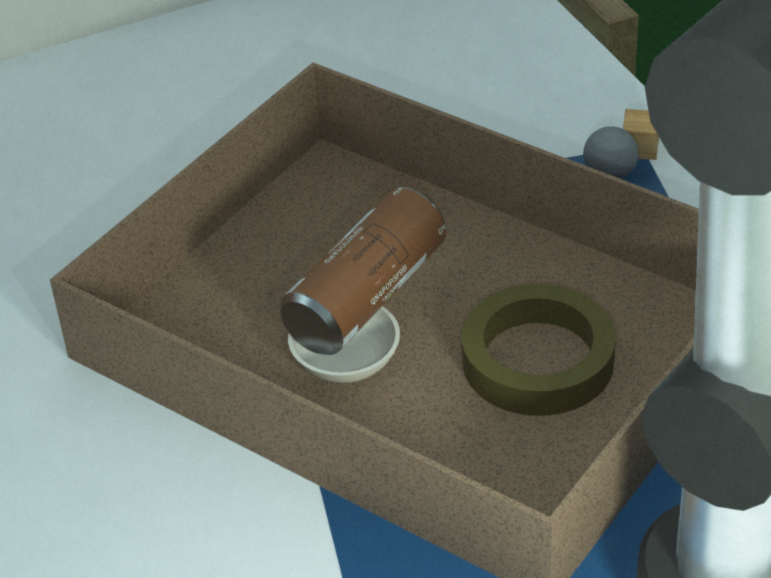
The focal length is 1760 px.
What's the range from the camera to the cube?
Its depth is about 54.3 inches.
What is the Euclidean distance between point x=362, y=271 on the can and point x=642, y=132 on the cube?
I'd say 11.9 inches.
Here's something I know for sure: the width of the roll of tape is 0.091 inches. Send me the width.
It looks closer to 4.1 inches, so I'd double-check that 0.091 inches.
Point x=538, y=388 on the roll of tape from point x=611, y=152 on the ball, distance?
About 9.9 inches, straight-line.
